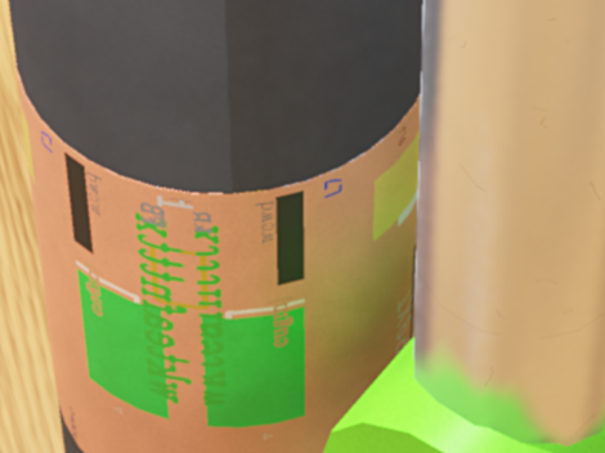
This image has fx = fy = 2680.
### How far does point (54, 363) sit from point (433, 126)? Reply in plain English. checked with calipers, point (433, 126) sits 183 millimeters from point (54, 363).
Between point (433, 126) and point (54, 363), the distance is 183 millimeters.

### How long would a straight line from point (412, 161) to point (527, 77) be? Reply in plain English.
The 3D distance between point (412, 161) and point (527, 77) comes to 112 millimeters.

